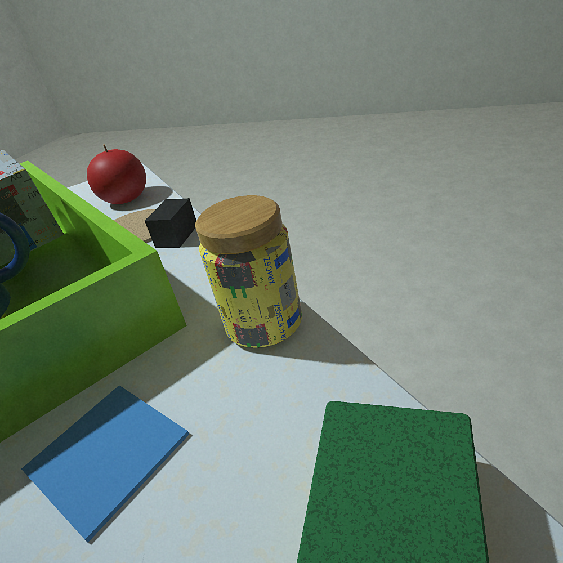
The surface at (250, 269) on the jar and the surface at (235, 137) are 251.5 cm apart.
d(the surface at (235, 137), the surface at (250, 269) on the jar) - 251.5 cm.
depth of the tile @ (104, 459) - 19.7 cm.
